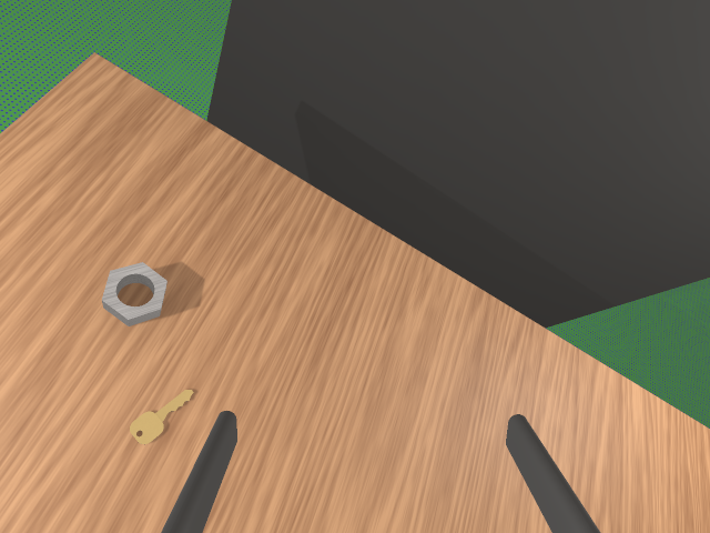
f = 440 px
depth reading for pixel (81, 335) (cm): 31
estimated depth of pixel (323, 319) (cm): 39.3
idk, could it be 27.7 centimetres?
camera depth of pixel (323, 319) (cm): 39.3
